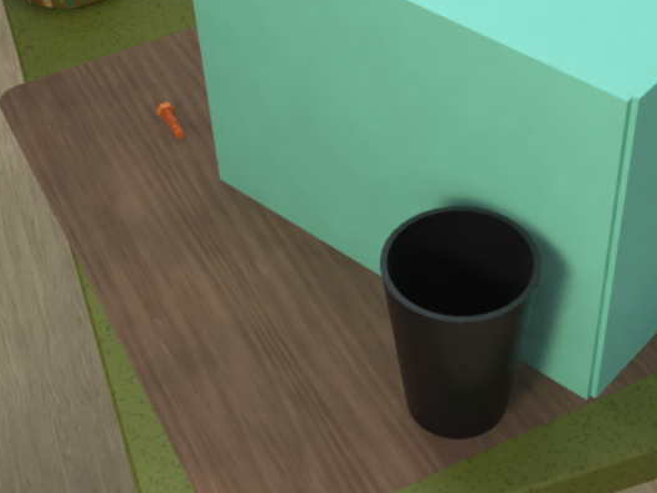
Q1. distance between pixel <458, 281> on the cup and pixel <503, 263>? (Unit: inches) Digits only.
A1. 1.1

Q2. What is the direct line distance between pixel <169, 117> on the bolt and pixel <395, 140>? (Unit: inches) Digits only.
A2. 8.7

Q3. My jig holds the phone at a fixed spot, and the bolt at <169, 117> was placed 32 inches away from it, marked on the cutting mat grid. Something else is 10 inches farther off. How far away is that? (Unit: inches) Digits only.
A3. 42

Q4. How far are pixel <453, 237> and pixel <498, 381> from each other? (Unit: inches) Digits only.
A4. 2.8

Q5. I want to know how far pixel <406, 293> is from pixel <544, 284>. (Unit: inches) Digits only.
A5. 2.6

